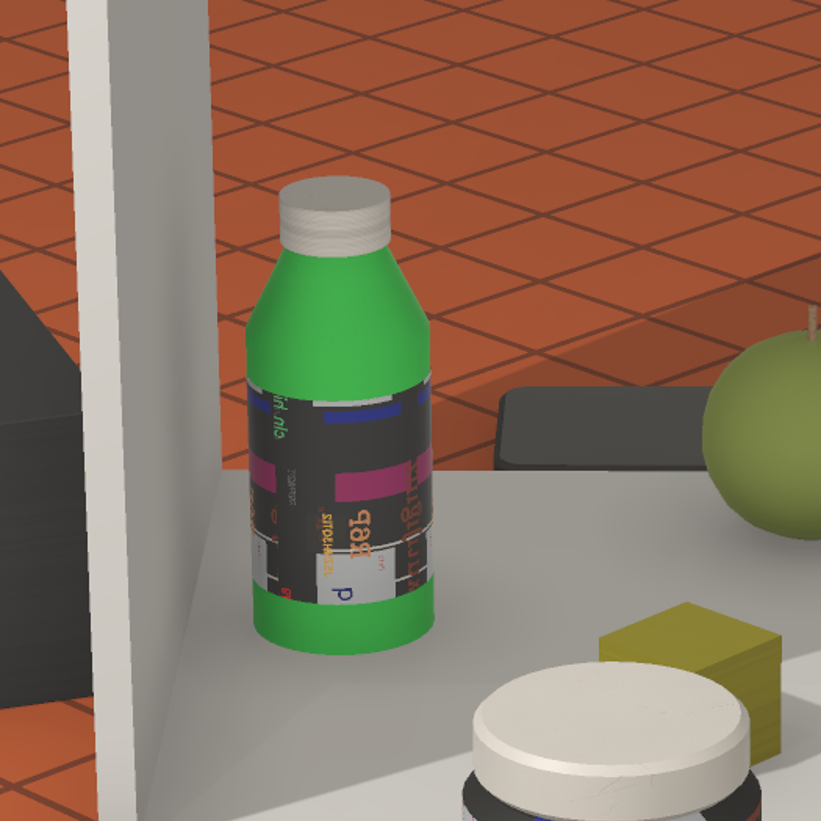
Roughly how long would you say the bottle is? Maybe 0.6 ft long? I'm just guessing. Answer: The longest visible dimension of the bottle is 0.4 ft.
